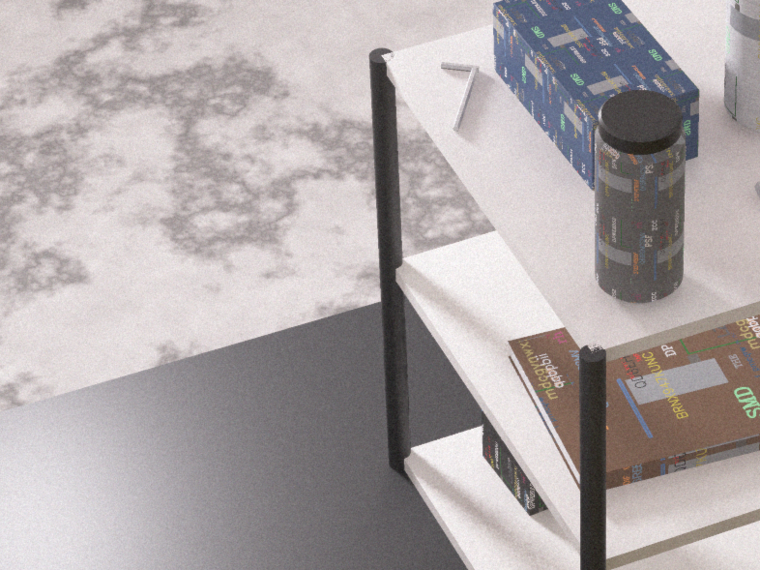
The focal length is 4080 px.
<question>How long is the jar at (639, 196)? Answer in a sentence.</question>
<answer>It measures roughly 0.16 meters.</answer>
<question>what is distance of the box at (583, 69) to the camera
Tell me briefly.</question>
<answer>Roughly 3.05 meters from the viewpoint.</answer>
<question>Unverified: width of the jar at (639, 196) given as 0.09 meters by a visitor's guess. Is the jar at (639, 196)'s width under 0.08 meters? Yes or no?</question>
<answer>Yes.</answer>
